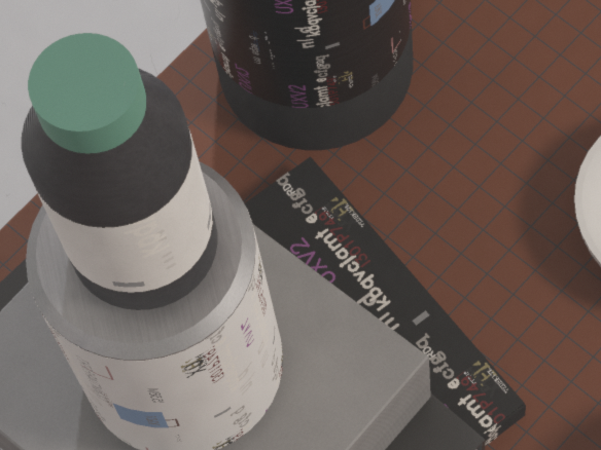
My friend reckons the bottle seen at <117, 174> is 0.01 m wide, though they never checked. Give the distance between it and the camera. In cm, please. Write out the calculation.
Actual size ≈ 4.5 cm
Opposite edges: (41, 200), (191, 140)
Size in pixels = √((191 − 41)² + (200 − 140)²) = 162 px
Focal length ≈ 1930 px
Distance = focal length × actual size / size in pixels = 1930 × 4.5 / 162 = 53.6 cm
